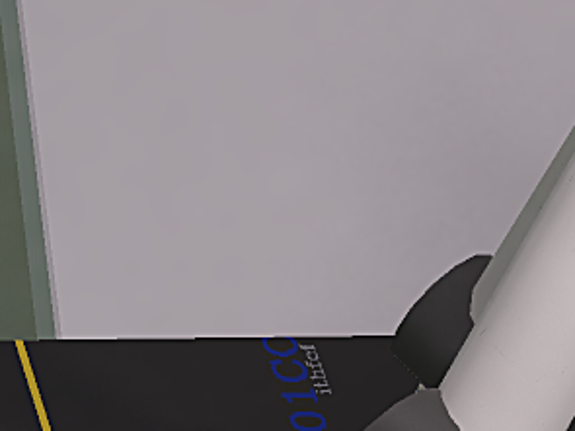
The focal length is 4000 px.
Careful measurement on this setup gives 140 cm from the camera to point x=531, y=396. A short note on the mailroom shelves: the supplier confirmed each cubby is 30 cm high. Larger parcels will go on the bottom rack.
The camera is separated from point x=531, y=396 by 140 cm.
